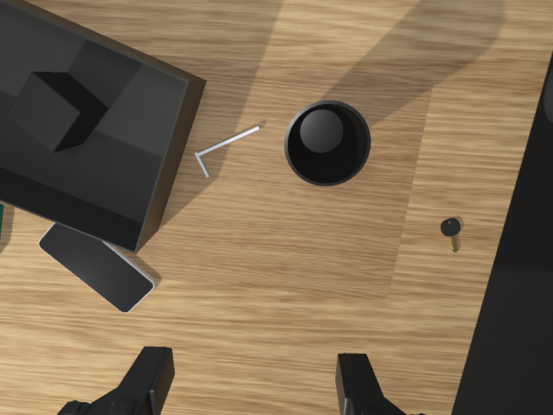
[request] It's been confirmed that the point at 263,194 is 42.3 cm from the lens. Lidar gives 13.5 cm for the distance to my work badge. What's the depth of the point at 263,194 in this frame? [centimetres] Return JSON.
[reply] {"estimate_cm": 42.3}
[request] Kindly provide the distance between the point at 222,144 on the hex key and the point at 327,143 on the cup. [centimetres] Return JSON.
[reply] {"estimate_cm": 11.8}
